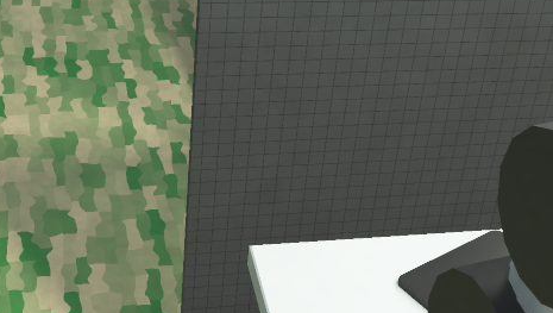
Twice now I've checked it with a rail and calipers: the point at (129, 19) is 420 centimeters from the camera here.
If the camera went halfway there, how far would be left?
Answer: 210 centimeters
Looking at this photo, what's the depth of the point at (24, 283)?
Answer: 307 centimeters
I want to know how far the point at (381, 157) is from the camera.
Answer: 229 centimeters
